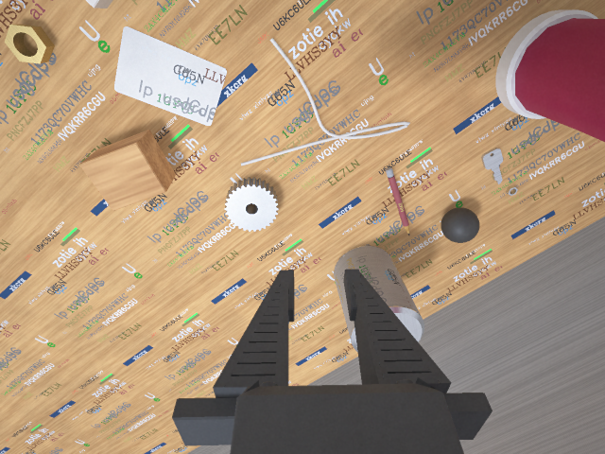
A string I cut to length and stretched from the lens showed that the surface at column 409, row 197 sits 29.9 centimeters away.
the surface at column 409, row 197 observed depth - 29.9 centimeters
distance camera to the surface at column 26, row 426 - 41.2 centimeters
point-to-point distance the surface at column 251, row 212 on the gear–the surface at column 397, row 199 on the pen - 12.1 centimeters
